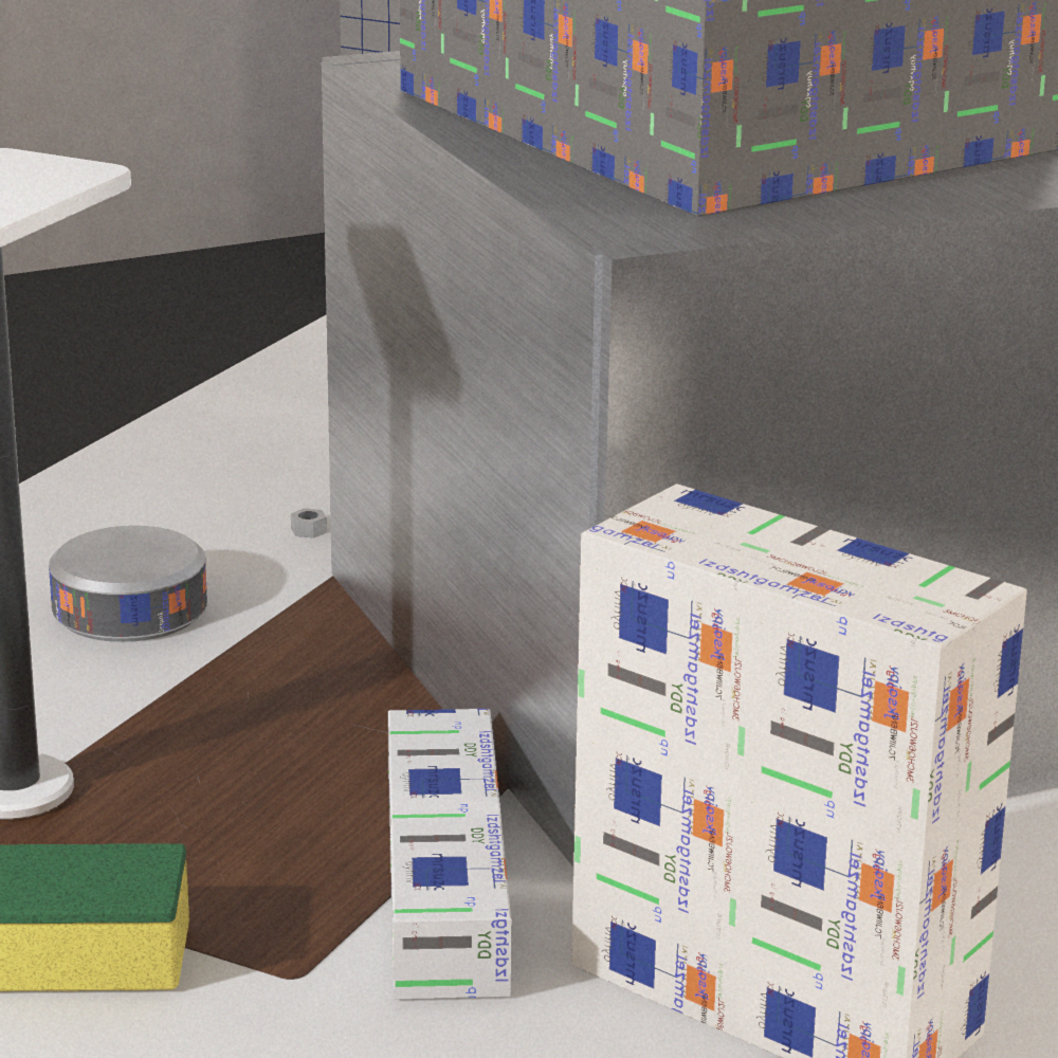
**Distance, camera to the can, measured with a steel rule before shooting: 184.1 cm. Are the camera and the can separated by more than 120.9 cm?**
Yes.

